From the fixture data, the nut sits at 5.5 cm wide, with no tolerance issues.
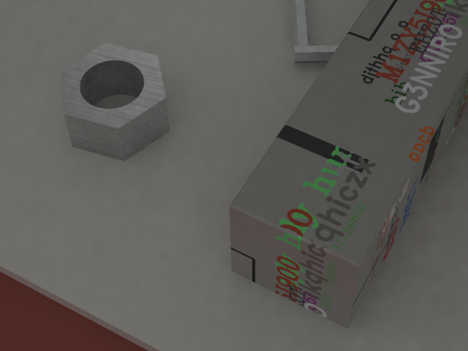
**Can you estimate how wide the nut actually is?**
5.5 cm

